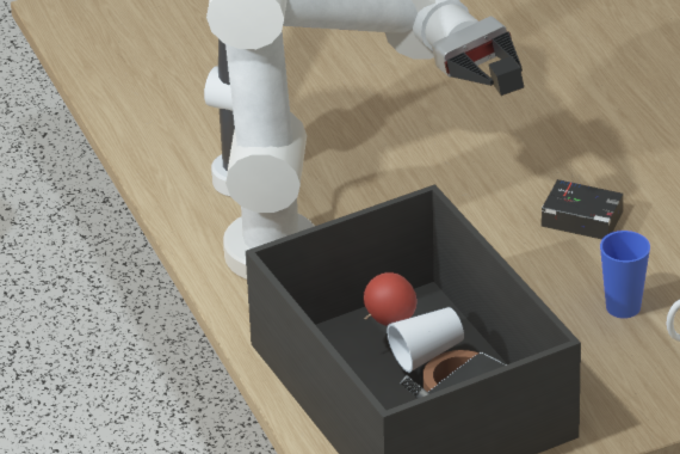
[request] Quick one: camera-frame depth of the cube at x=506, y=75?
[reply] About 4.62 m from the camera.
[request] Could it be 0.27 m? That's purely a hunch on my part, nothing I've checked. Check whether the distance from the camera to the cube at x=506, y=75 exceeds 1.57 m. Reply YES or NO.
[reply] YES
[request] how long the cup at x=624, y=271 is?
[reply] Approximately 0.12 m.
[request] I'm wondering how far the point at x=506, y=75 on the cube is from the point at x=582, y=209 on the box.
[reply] ~0.34 m
